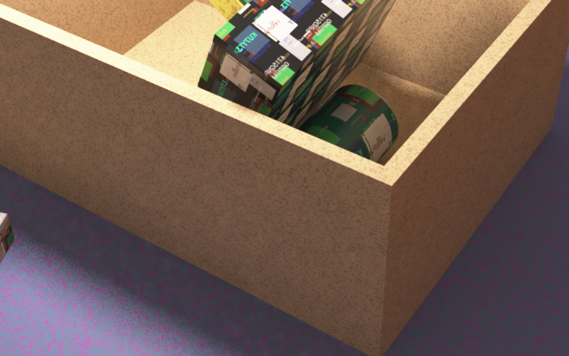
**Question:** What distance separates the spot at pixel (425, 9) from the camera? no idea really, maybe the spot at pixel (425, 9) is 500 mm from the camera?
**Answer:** about 880 mm

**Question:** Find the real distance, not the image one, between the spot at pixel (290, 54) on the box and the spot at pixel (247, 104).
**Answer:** about 47 mm

